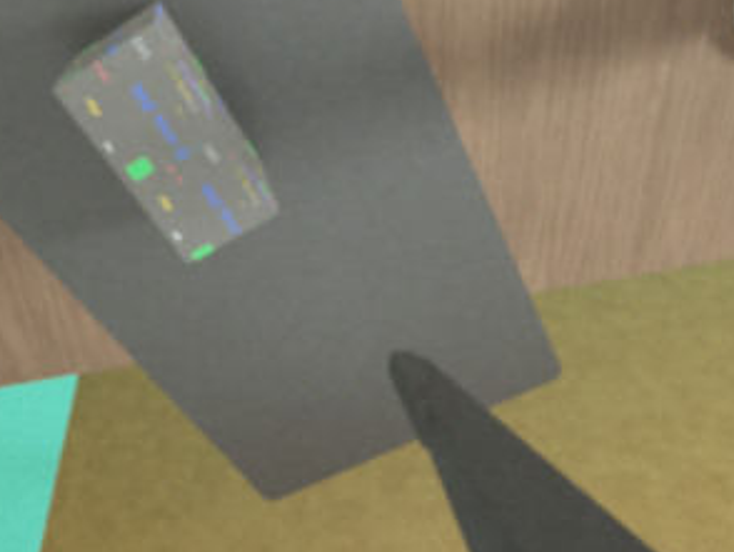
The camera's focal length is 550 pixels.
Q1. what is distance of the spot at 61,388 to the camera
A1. The spot at 61,388 sits about 1.425 m away.

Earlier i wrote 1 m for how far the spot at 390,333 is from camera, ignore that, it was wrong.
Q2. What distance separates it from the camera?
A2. Looks like 0.42 m.

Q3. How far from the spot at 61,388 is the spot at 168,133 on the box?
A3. My estimate is 1.481 m.

